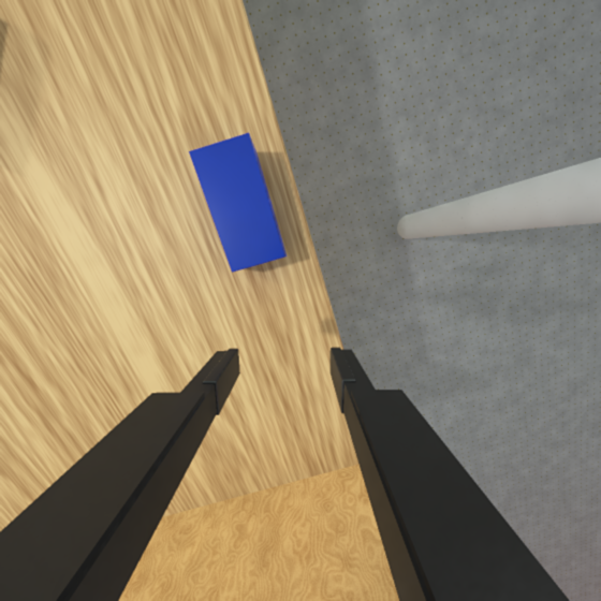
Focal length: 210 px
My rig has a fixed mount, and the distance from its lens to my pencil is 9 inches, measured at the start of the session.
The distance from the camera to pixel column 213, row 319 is 10 inches.
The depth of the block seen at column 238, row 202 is 8 inches.
